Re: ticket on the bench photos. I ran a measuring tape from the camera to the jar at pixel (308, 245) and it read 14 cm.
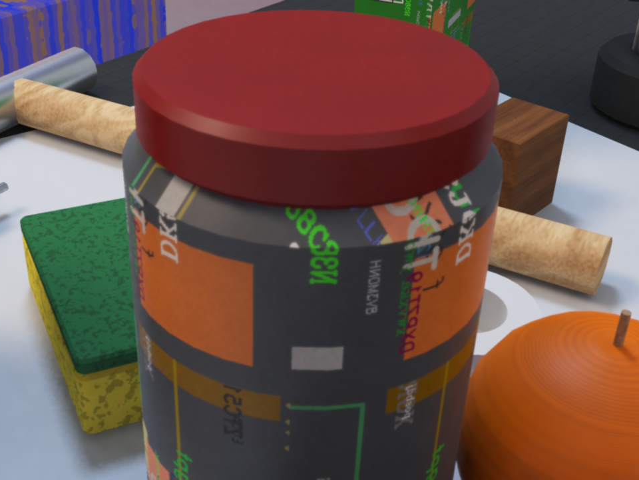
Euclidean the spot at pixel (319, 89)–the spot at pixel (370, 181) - 2.1 cm
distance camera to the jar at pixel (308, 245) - 14 cm
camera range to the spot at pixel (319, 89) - 15 cm
